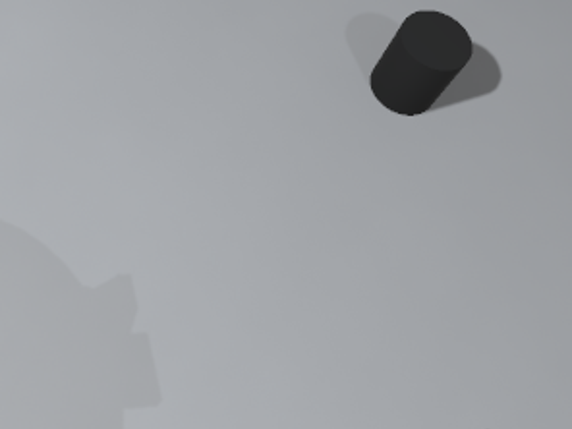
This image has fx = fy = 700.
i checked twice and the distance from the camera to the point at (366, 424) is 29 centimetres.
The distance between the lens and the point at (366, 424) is 29 centimetres.
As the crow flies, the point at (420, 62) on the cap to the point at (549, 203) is 9 centimetres.
